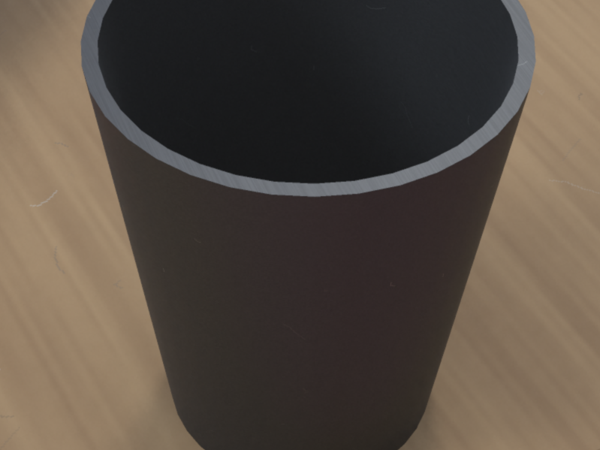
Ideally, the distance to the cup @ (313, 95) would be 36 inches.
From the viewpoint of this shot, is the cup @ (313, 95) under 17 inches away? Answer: Yes
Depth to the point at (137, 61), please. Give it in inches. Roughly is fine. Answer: The point at (137, 61) sits about 12 inches away.
